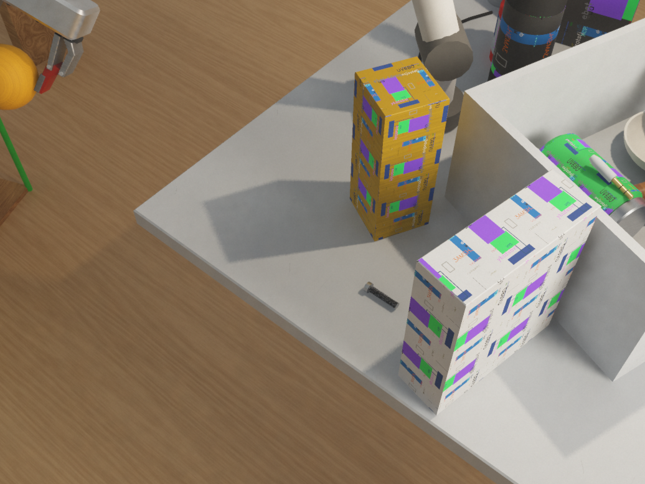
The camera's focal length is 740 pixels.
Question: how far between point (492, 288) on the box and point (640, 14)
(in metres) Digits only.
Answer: 2.464

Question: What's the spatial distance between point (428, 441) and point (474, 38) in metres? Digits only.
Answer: 0.921

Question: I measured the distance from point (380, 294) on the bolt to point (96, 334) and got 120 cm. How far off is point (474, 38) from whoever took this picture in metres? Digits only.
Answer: 1.136

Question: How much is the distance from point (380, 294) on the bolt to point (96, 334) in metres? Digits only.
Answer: 1.2

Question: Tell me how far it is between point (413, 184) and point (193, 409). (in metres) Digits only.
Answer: 1.07

